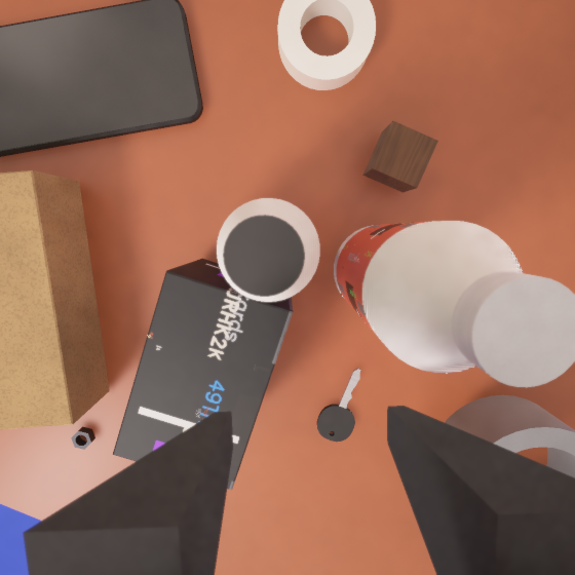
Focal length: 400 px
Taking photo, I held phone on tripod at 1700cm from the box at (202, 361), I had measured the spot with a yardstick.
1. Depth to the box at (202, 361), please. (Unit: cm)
I think there's been a mix-up: it looks like 19.6cm, not 1700cm.
